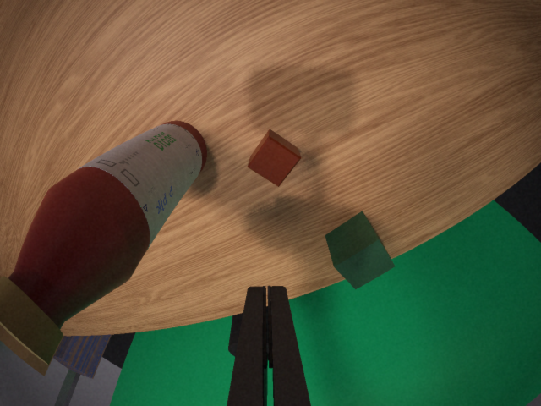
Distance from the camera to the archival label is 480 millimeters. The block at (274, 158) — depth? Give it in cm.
15.3 cm
